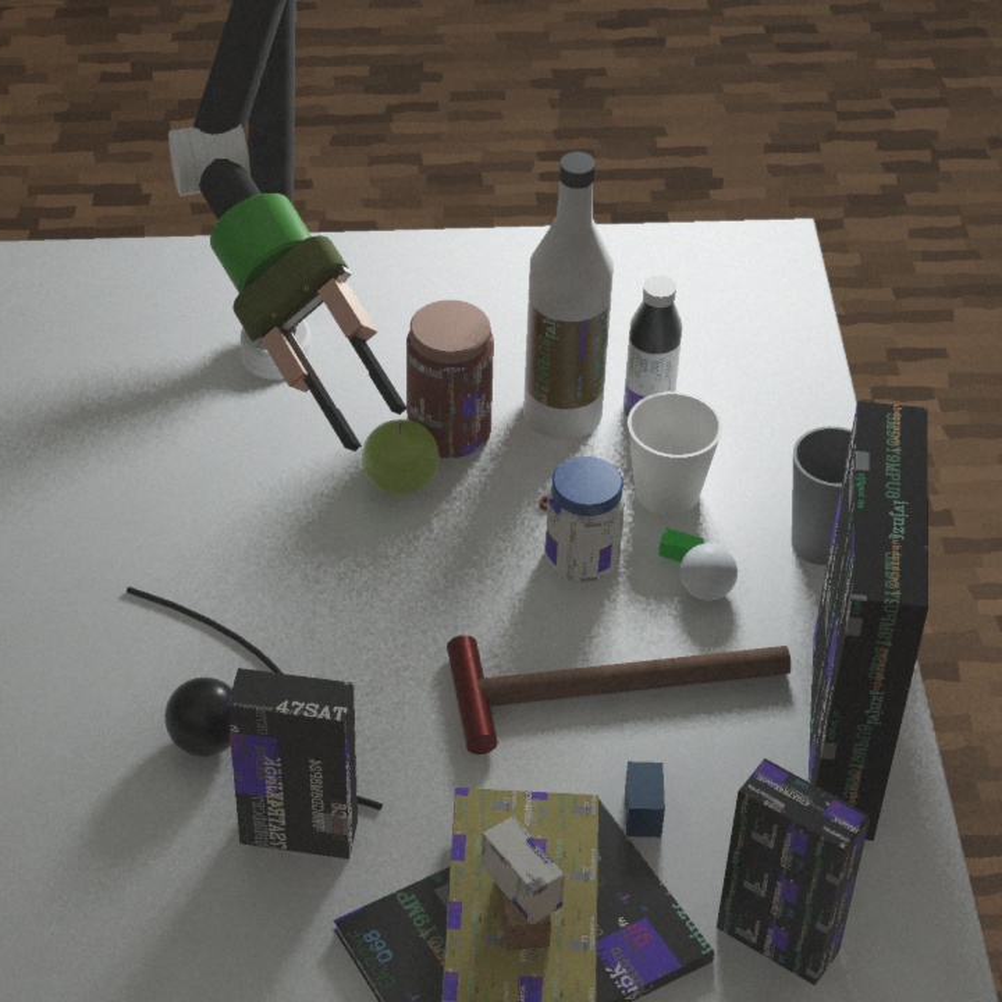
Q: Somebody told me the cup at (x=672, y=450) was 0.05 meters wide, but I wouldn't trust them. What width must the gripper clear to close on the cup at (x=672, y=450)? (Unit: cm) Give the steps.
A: Depth ≈ 212.2 cm
Edges: (631, 452), (714, 452)
Apparent size = 714 − 631 = 83 px
Focal length ≈ 2370 px
Physical size = depth × apparent size / focal length = 212.2 × 83 / 2370 = 7.4 cm
